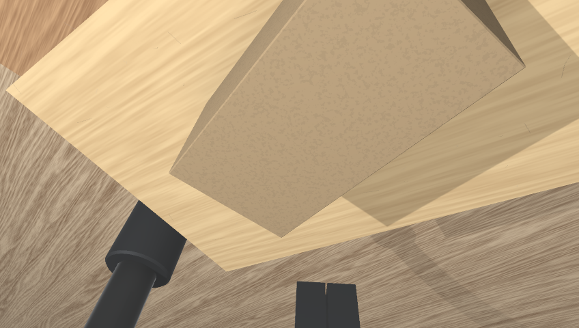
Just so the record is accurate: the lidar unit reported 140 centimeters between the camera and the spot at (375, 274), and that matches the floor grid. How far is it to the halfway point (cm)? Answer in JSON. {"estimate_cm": 70}
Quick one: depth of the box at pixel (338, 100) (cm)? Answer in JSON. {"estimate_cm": 18.4}
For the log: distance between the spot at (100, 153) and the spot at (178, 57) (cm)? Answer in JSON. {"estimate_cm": 14.3}
